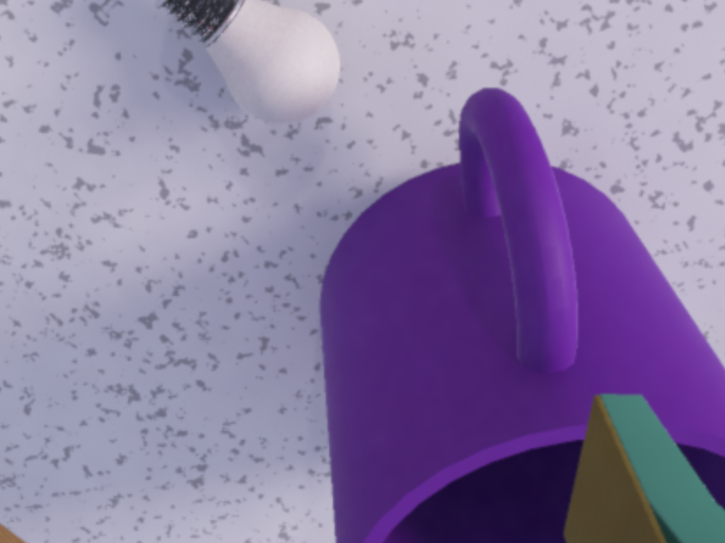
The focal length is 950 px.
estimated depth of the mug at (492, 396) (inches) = 6.5
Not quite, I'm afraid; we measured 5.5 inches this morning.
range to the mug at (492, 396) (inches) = 5.5
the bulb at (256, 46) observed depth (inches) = 6.4
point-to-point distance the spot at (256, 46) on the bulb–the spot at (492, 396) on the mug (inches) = 2.8
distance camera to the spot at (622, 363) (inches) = 5.6
